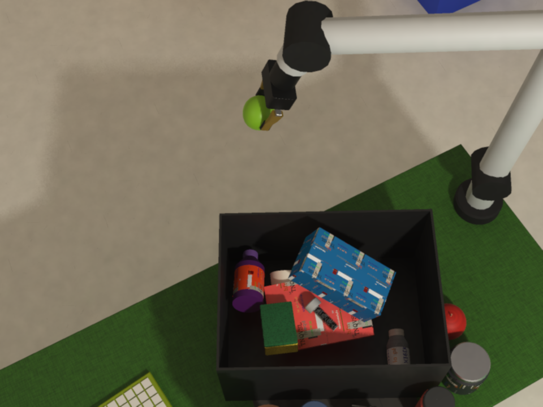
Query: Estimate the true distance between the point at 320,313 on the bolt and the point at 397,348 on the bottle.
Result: The Euclidean distance from the point at 320,313 on the bolt to the point at 397,348 on the bottle measures 0.6 feet.
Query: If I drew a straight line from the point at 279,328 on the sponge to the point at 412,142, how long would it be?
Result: A straight line from the point at 279,328 on the sponge to the point at 412,142 would be 4.2 feet long.
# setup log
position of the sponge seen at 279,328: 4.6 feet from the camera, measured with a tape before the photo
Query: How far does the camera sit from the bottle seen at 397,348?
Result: Relative to the camera, the bottle seen at 397,348 sits at a depth of 4.9 feet.
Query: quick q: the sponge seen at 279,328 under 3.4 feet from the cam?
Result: Nope.
